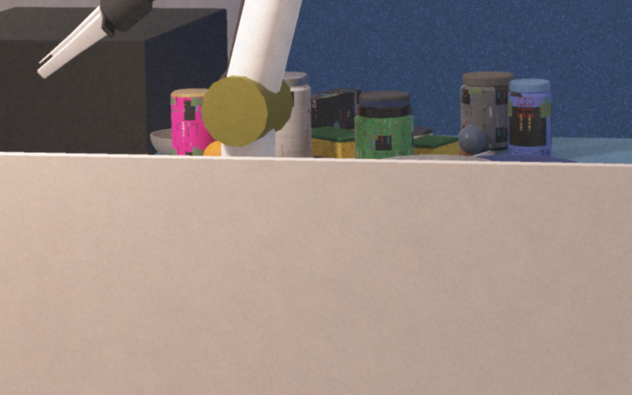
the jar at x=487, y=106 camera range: 3.7 metres.
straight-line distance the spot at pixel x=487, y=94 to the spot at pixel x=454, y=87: 2.9 metres.
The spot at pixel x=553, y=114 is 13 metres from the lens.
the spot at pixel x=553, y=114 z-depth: 13 metres.
